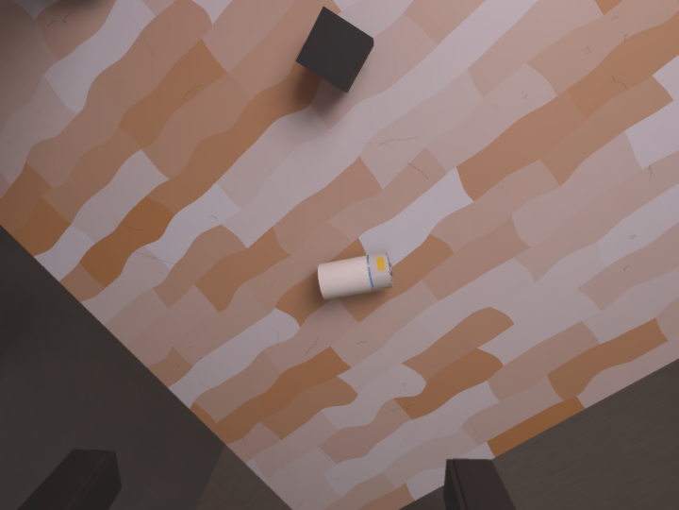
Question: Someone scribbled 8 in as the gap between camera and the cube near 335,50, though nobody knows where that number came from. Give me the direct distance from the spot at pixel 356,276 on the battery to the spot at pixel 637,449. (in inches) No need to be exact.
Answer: Somewhere around 52 in.

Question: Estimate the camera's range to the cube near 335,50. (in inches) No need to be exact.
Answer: Estimated at 10 in.

